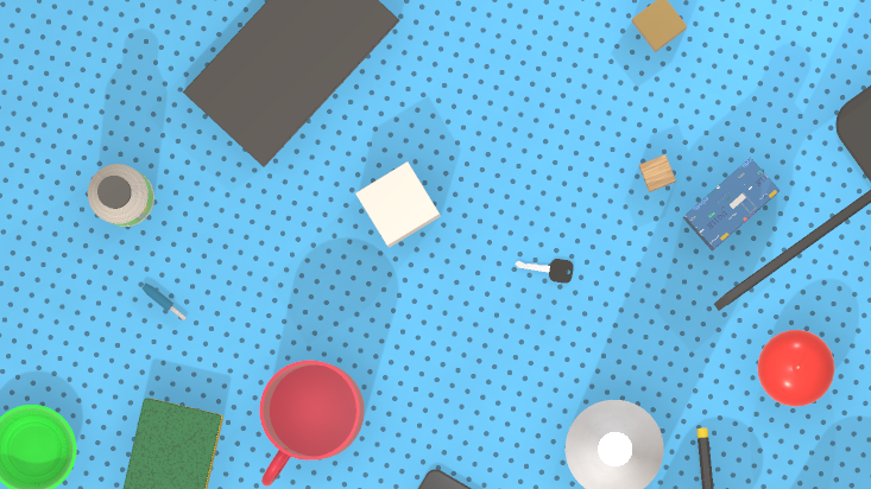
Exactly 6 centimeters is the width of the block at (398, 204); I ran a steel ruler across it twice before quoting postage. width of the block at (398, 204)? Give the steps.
Physical size = 6.0 cm (from the question)
There's nothing to calculate: the width is 6.0 cm.
